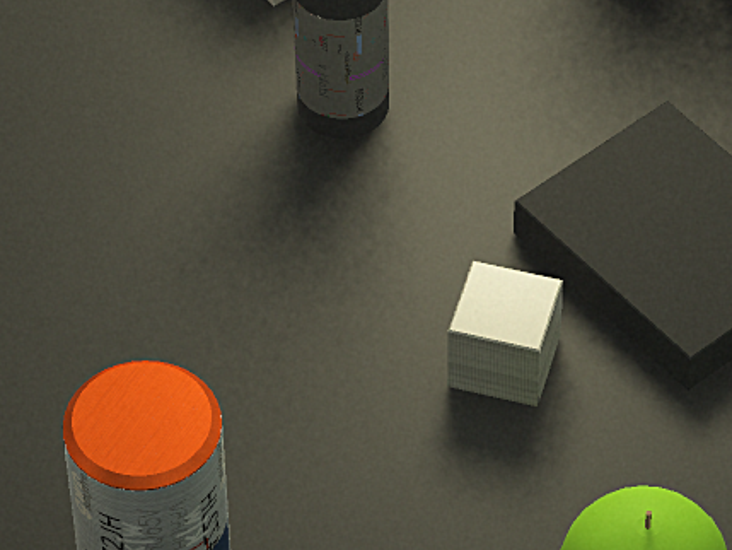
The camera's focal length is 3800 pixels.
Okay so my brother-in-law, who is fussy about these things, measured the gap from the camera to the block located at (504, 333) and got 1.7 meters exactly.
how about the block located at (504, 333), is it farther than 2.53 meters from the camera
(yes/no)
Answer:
No
